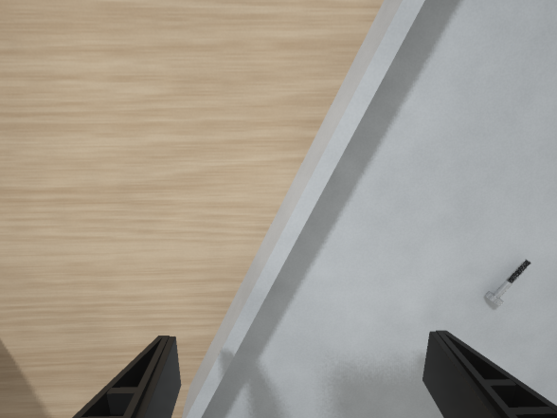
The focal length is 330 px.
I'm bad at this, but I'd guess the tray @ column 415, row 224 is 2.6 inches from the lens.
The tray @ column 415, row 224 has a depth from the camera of 5.7 inches.
